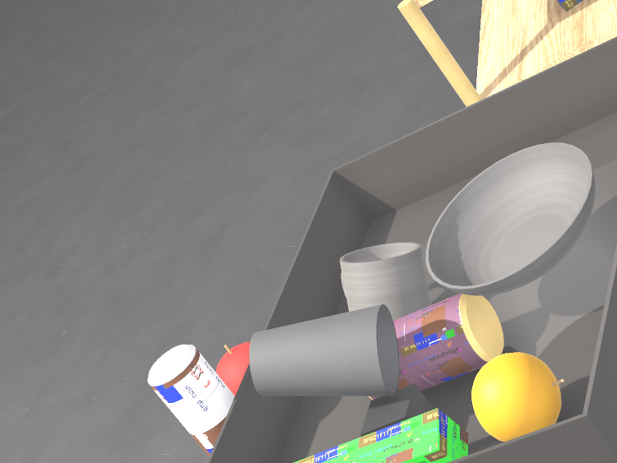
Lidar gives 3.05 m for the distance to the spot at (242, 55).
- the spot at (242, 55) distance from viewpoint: 3.05 m
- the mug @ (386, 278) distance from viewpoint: 1.86 m
